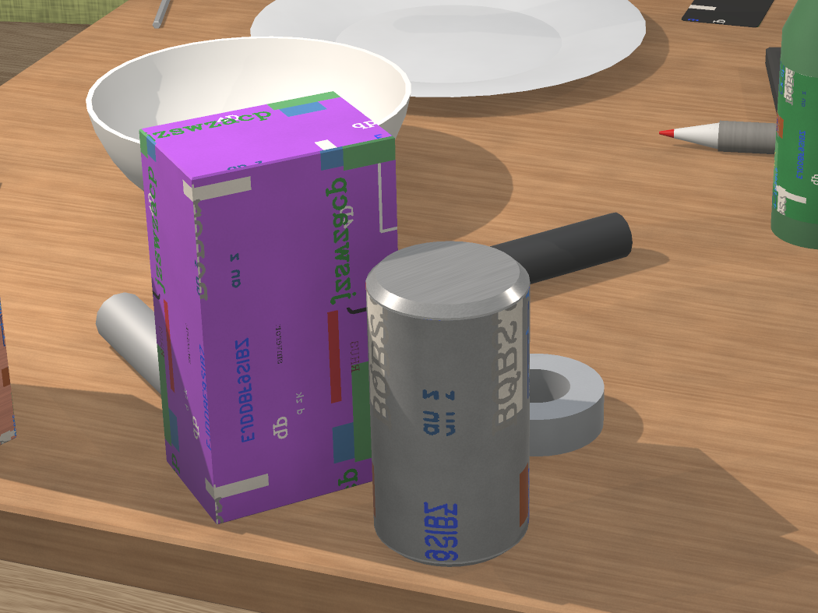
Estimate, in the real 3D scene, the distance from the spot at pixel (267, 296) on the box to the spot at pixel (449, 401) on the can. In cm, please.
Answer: 9.3 centimeters
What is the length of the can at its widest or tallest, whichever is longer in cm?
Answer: 13.4 centimeters
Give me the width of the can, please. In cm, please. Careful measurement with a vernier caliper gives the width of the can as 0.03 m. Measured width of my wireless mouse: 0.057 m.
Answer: 3 centimeters
